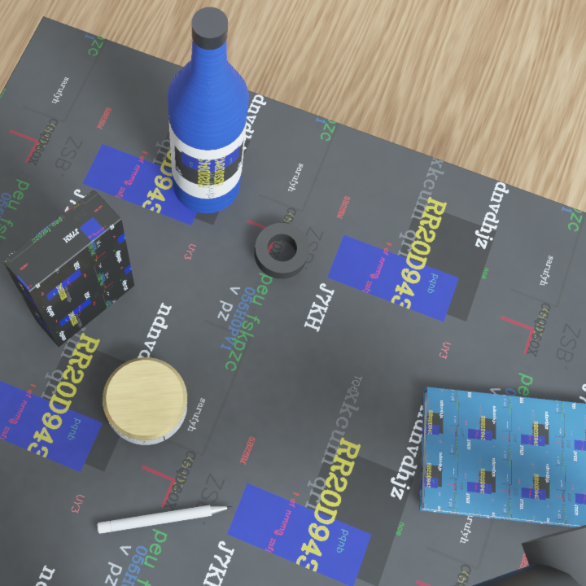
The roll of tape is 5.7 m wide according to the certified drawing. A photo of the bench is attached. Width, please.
It looks closer to 5.7cm, so I'd double-check that 5.7 m.
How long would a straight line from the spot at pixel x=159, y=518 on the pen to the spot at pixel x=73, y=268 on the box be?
26.7cm
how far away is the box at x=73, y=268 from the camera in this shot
83.4cm
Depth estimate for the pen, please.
91cm
